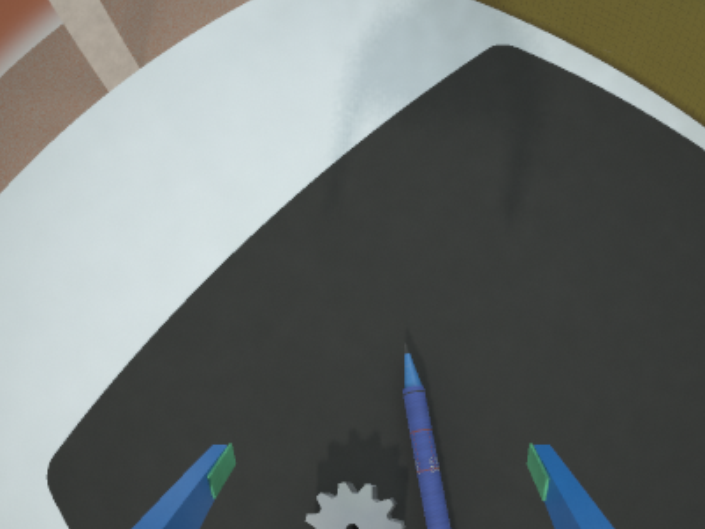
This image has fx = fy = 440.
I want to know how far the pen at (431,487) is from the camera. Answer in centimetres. 17.9 centimetres.
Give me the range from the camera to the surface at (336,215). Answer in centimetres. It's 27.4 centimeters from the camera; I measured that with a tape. 27.4 centimetres.
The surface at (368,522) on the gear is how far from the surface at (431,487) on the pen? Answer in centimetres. 3.3 centimetres.
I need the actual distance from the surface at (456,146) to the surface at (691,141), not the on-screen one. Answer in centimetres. 18.7 centimetres.
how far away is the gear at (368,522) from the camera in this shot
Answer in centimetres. 17 centimetres.
